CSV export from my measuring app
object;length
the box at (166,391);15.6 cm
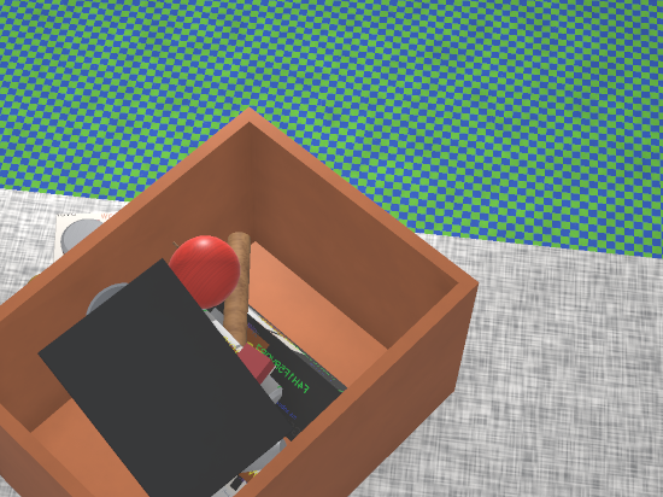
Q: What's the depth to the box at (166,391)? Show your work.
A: Physical size: about 15.6 cm, as given
Edge pixels: (100, 306), (232, 478)
Size in pixels = sqrt((232 - 100)^2 + (478 - 306)^2) = 217 px
Focal length: about 1300 px
Distance from the camera = focal length * physical size / size in pixels = 1300 * 15.6 / 217 = 93.5 cm
